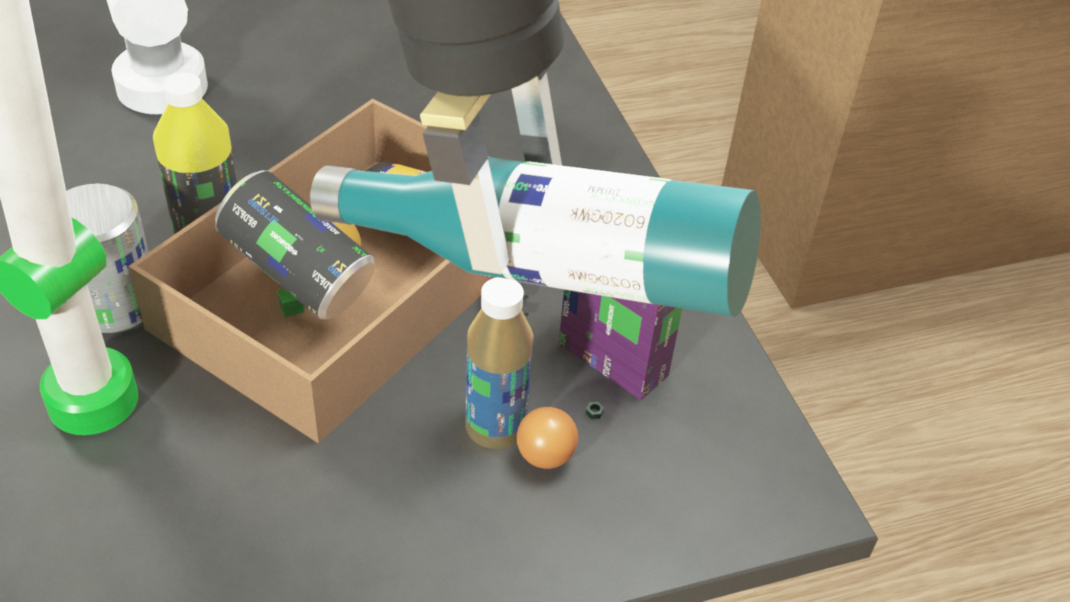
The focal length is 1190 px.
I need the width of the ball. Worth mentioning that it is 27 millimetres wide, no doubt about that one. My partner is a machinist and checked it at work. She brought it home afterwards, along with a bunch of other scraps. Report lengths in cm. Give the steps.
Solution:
Actual span ≈ 2.7 cm (from the question)
There's nothing to calculate: the width is 2.7 cm.
